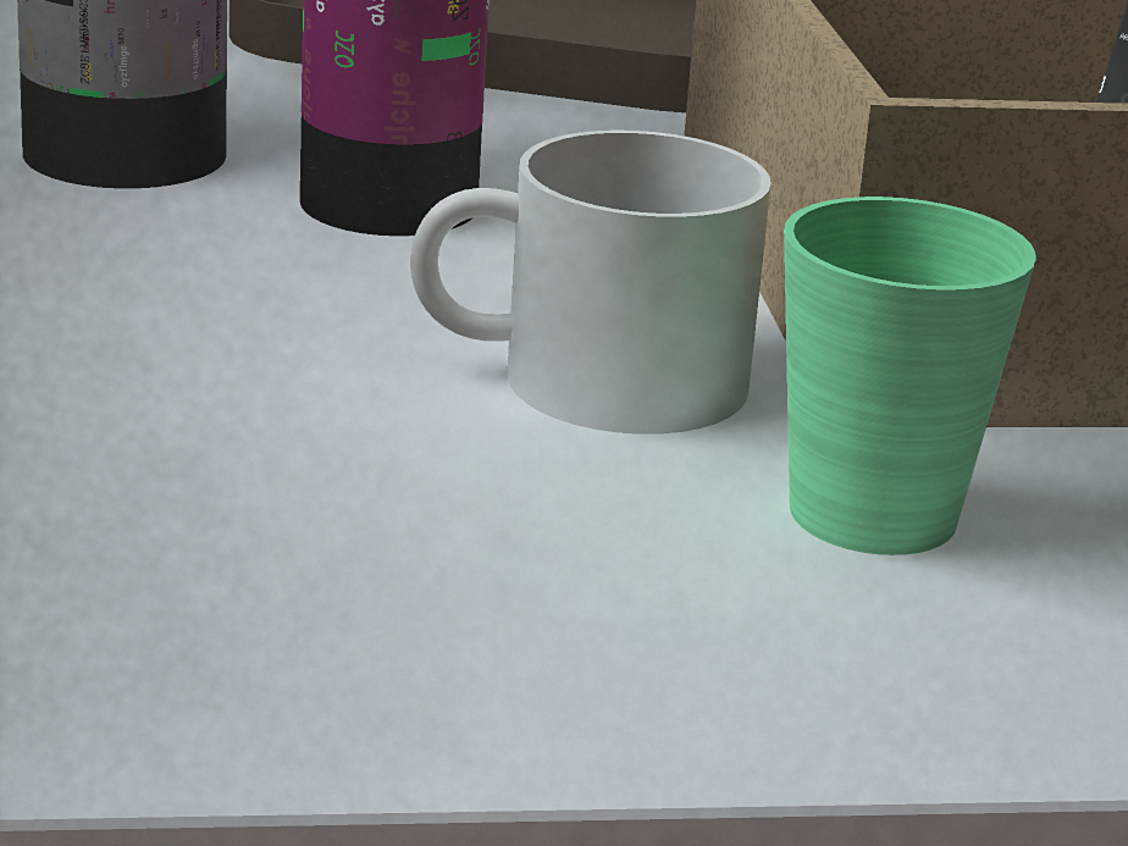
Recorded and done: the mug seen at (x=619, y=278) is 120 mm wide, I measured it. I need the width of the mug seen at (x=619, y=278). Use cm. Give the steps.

Physical size = 12.0 cm (from the question)
There's nothing to calculate: the width is 12.0 cm.
